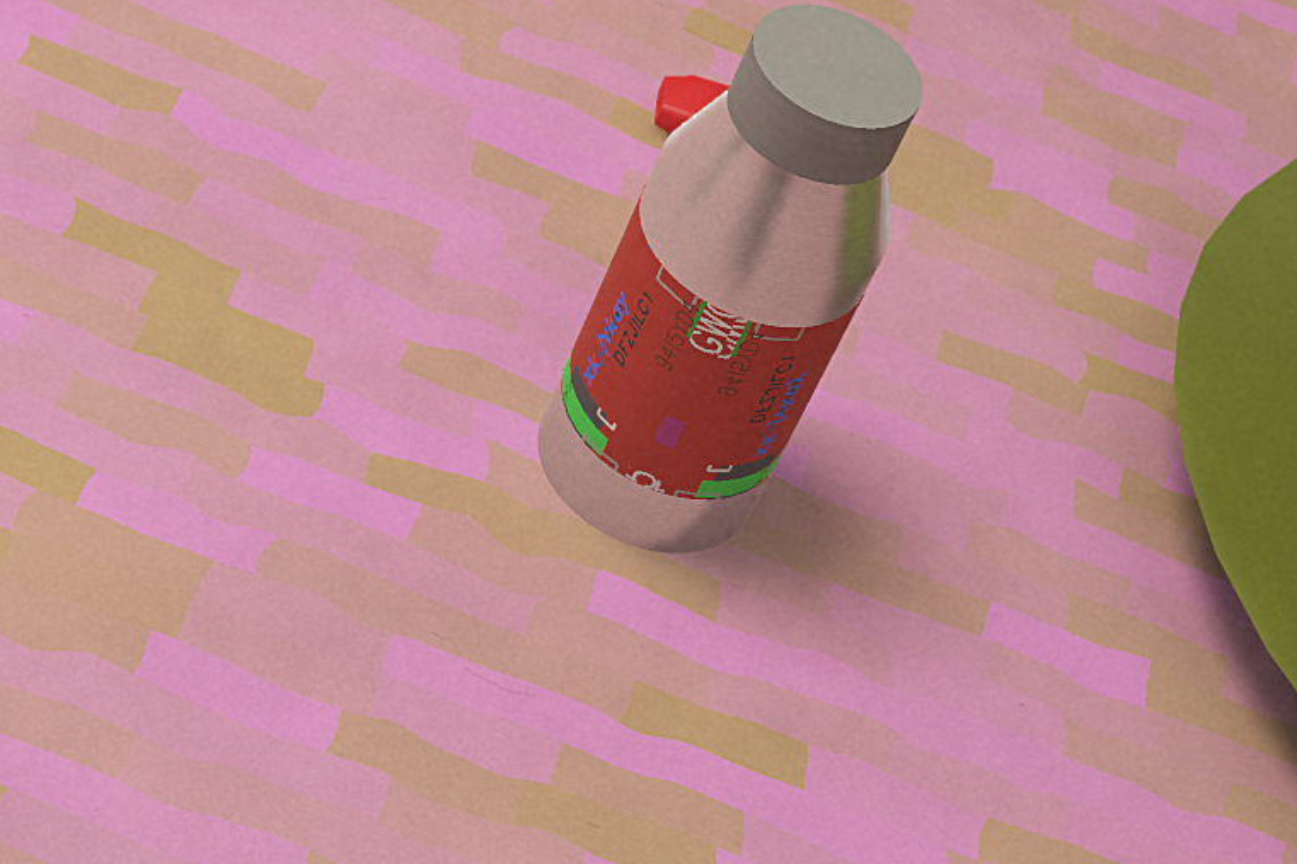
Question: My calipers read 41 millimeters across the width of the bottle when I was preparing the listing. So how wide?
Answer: 41 millimeters

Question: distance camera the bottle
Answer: 550 millimeters

